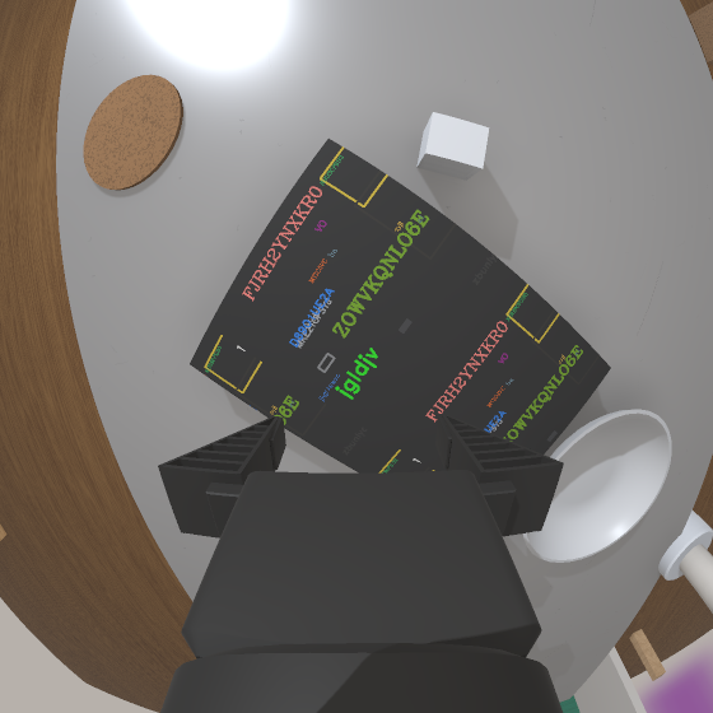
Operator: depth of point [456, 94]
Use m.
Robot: Around 0.17 m
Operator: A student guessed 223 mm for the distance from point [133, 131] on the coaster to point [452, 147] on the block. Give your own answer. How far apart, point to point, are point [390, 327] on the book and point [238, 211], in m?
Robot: Around 0.114 m
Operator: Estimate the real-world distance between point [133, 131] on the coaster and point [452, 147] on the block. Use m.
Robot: Around 0.205 m
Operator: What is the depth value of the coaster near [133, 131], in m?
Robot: Around 0.173 m
